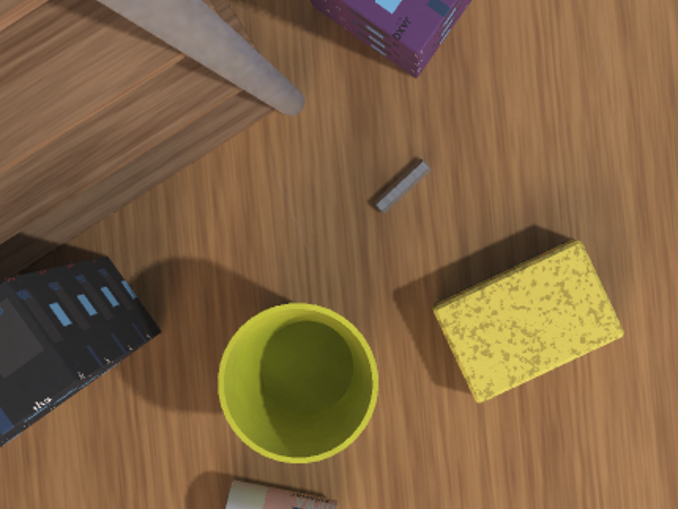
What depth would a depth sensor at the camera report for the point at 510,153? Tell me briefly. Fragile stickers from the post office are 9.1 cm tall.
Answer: The point at 510,153 sits 103 cm from the camera.
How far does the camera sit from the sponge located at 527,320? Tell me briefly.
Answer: The sponge located at 527,320 is at a depth of 99.7 cm.
